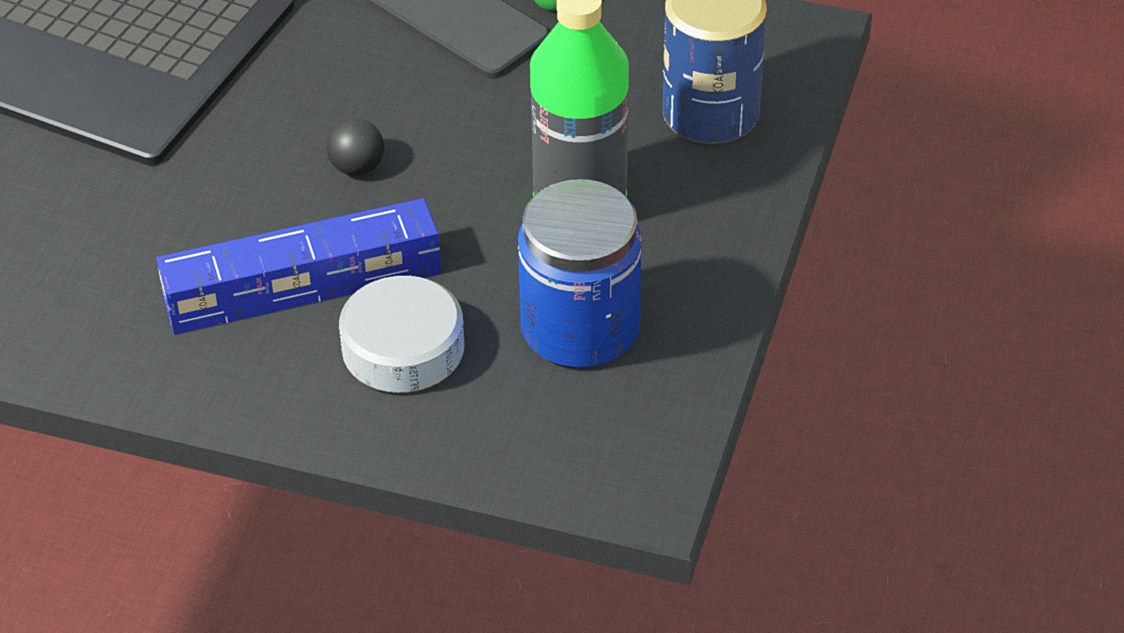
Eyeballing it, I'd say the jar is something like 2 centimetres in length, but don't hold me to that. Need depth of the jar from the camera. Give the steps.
True span ≈ 12.9 cm
Edges: (580, 179), (580, 366)
Apparent span = 366 − 179 = 187 px
Focal length ≈ 2490 px
Depth = focal length × true span ÷ apparent span = 2490 × 12.9 ÷ 187 = 171.8 cm
